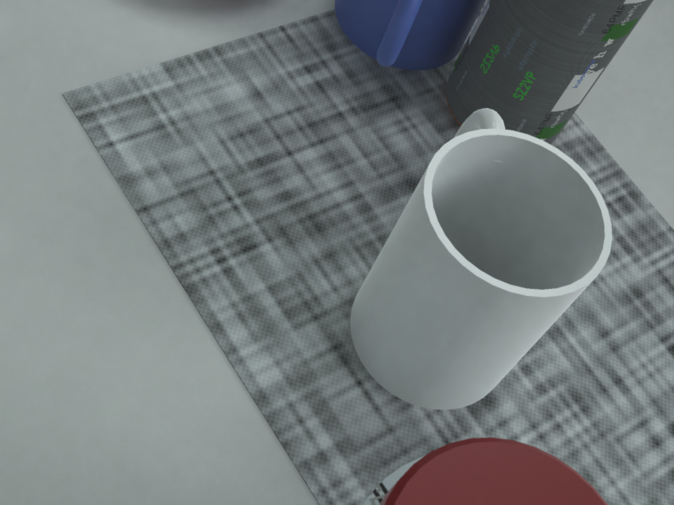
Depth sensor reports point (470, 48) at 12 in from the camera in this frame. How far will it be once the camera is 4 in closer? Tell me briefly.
It works out to 8 in.
